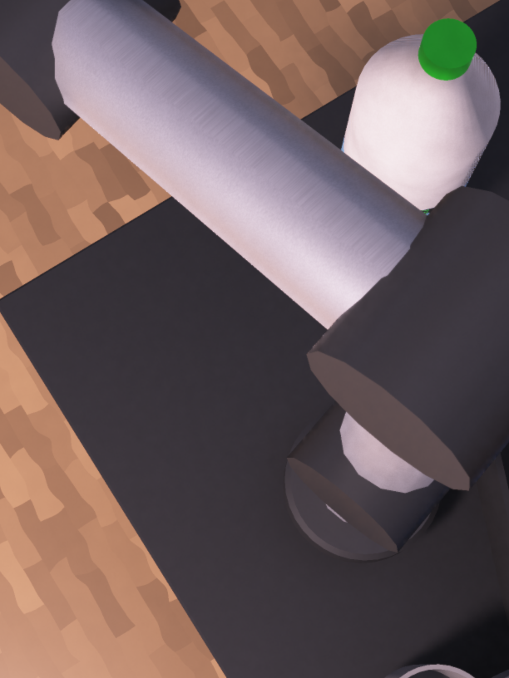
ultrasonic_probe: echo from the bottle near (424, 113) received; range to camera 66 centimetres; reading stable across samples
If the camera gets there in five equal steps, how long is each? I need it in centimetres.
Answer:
13.2 centimetres
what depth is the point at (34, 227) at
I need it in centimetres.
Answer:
about 142.9 centimetres
